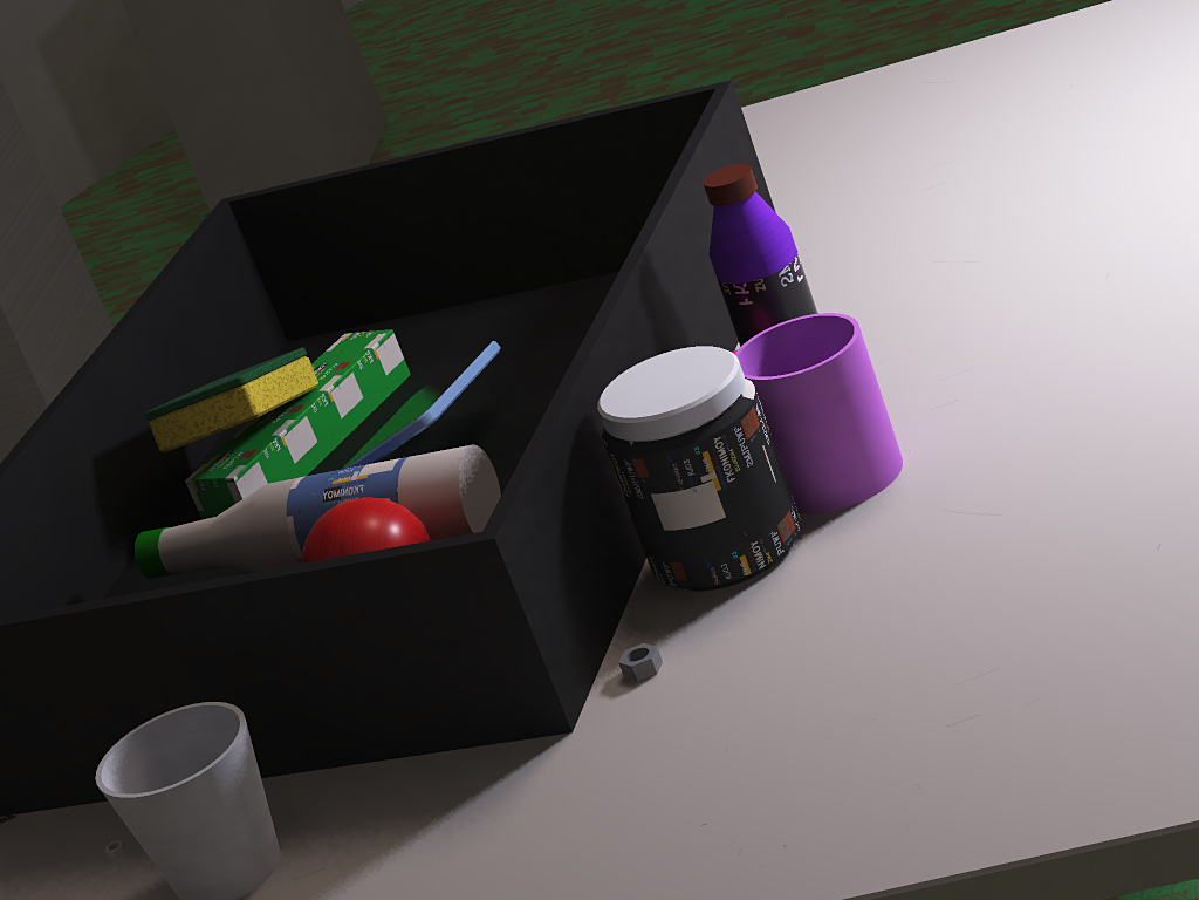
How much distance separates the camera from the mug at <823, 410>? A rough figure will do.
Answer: 1.5 m
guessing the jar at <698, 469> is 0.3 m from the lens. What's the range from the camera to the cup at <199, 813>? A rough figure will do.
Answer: 1.4 m
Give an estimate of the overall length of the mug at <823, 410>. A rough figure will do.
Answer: 0.1 m
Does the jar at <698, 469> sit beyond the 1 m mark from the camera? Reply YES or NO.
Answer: YES
